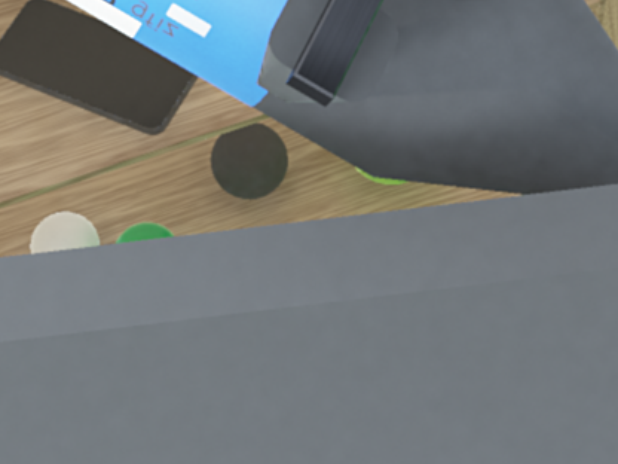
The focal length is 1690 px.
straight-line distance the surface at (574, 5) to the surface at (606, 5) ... 84.8 cm
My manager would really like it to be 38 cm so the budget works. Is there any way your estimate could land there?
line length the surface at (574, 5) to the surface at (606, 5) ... 84.8 cm
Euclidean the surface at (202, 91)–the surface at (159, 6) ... 83.1 cm
